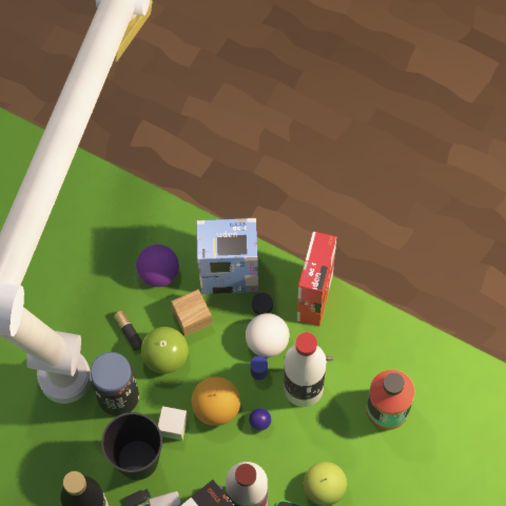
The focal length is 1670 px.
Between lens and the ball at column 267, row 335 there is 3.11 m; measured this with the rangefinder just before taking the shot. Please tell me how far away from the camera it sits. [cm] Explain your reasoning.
Distance from the camera: about 311.0 cm (given)
There's nothing to calculate: the depth is 311.0 cm.
